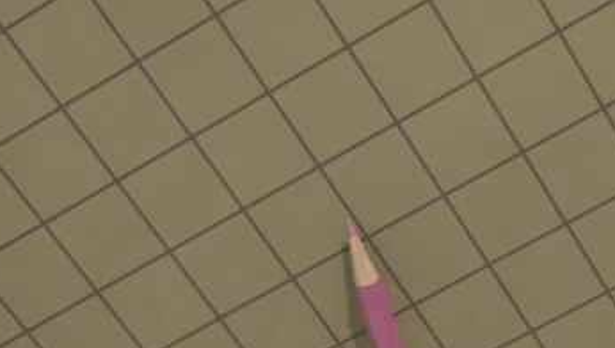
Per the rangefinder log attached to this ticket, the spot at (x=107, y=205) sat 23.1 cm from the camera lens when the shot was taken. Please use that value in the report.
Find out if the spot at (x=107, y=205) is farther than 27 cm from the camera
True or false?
False

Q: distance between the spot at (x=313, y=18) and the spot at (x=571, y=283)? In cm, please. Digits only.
7

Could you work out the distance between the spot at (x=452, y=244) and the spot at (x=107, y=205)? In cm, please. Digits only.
6.4

